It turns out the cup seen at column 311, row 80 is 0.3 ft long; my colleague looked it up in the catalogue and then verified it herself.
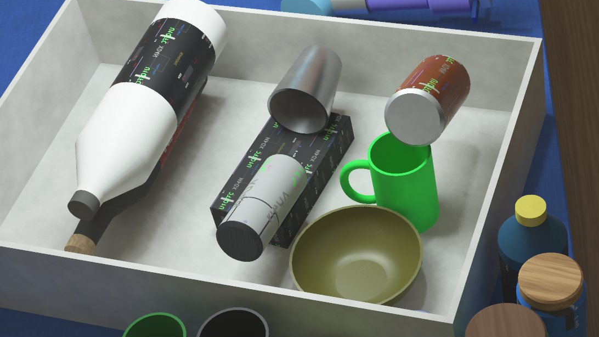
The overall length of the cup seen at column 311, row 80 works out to 0.3 ft.
